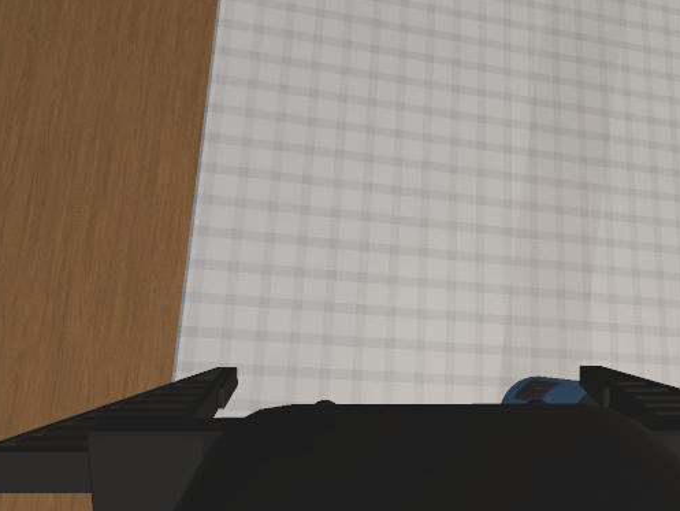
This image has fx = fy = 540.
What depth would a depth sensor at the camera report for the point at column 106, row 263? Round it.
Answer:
104 cm.
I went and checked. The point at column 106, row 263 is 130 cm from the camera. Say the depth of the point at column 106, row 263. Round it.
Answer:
130 cm.
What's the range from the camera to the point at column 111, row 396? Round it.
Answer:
126 cm.
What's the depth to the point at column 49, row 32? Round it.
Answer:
136 cm.
